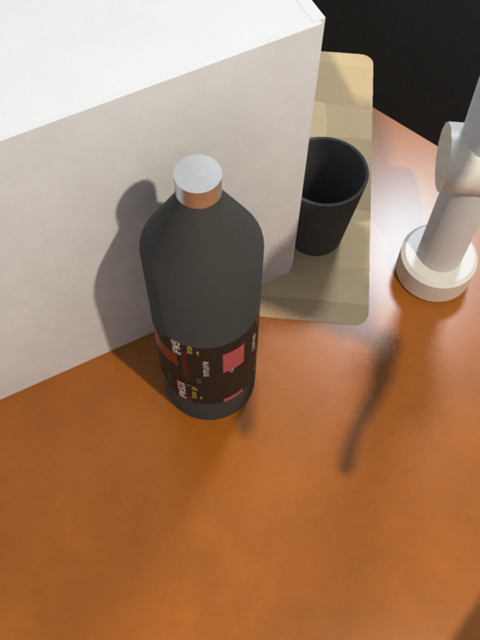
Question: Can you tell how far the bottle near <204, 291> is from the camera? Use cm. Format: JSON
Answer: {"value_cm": 52.6}

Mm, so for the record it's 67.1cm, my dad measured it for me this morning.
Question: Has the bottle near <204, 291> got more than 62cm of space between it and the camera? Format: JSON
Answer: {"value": true}

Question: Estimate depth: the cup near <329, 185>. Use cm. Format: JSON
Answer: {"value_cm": 103.1}

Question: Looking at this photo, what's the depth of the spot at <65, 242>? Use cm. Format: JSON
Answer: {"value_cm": 75.4}

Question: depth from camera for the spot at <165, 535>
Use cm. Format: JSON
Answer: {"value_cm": 87.3}

